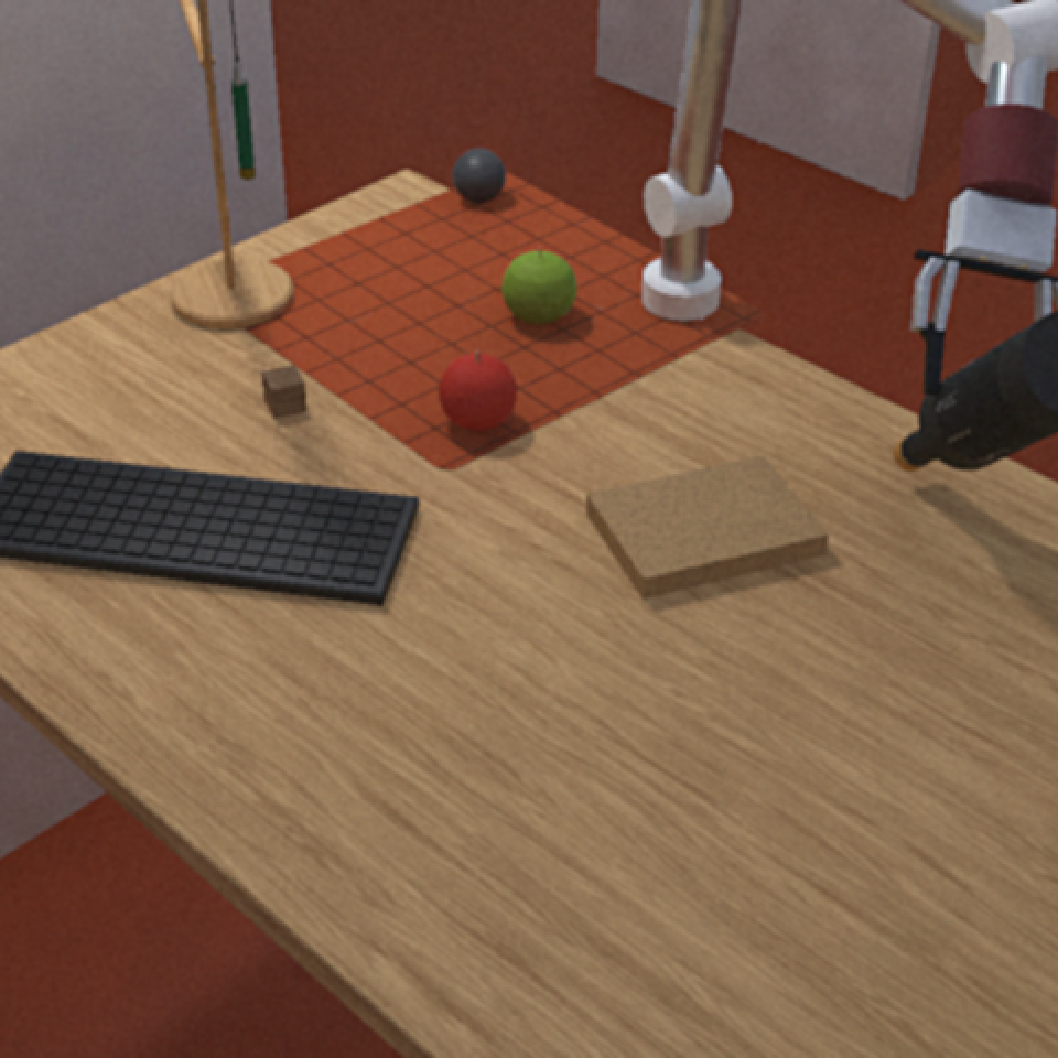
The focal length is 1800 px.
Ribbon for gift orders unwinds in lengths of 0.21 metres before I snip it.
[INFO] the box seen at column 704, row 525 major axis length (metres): 0.17
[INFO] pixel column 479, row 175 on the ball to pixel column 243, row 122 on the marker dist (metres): 0.44
